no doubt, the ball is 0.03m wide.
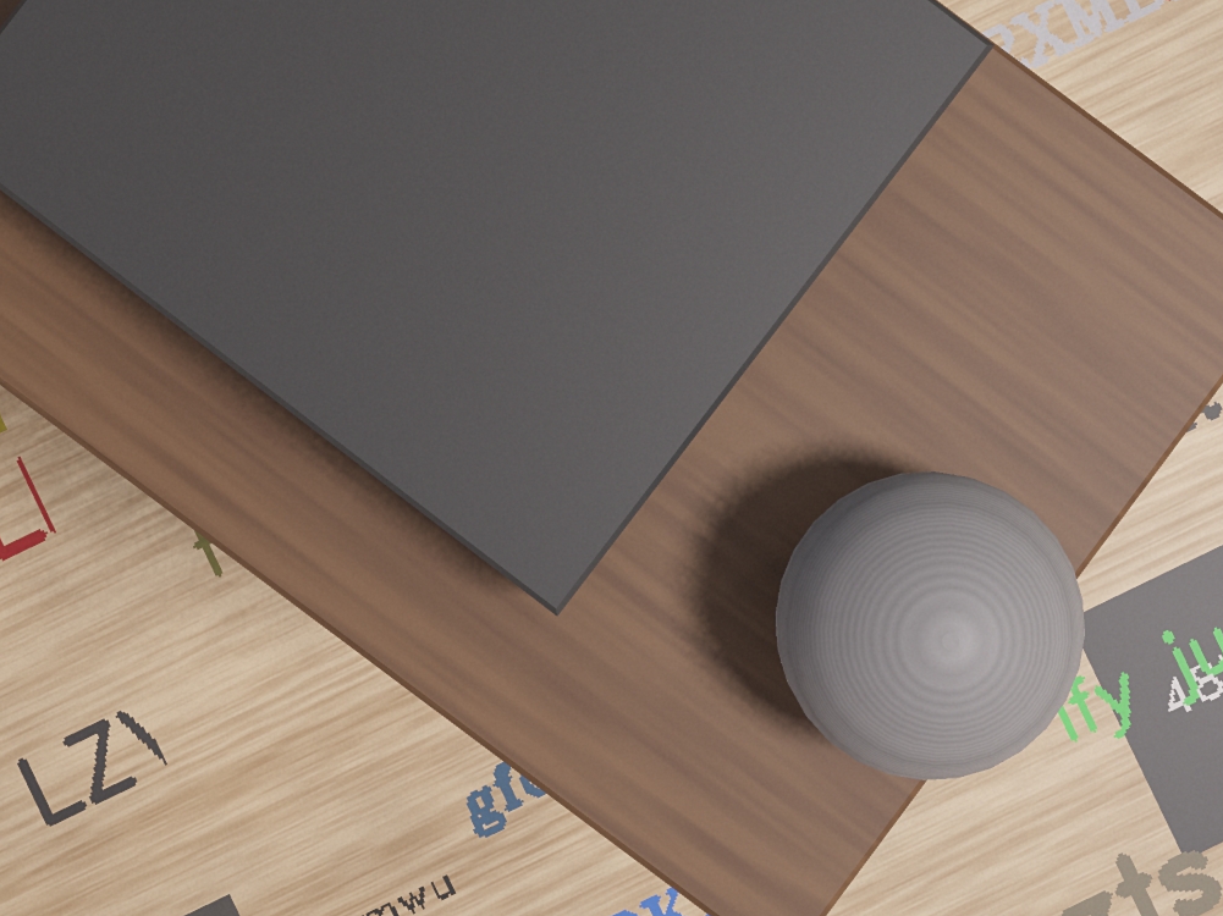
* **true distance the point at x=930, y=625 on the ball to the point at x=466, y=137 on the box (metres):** 0.066
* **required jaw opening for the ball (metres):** 0.03
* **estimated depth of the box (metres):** 0.226
